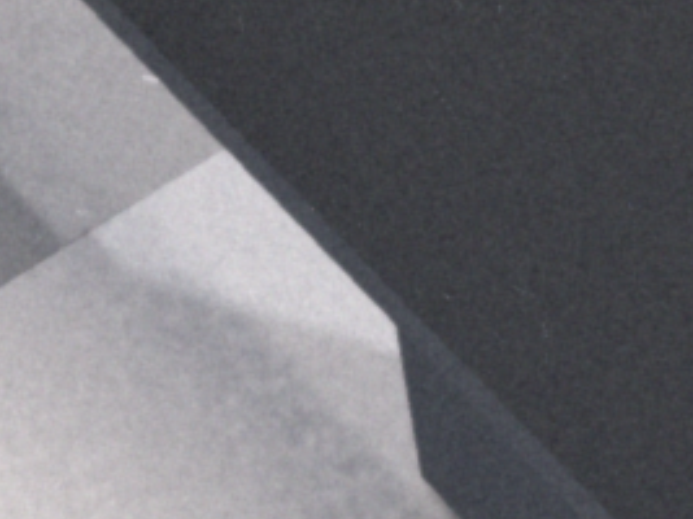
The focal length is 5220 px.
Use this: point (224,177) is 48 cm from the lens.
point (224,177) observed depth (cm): 48
